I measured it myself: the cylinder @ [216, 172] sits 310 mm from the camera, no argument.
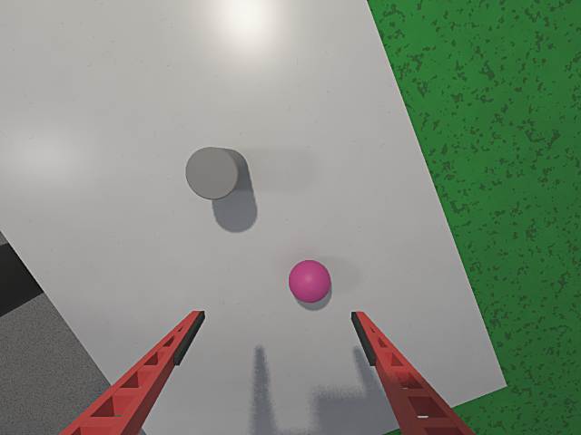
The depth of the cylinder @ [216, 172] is 310 mm.
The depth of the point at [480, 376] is 472 mm.
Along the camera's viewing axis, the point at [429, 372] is 469 mm out.
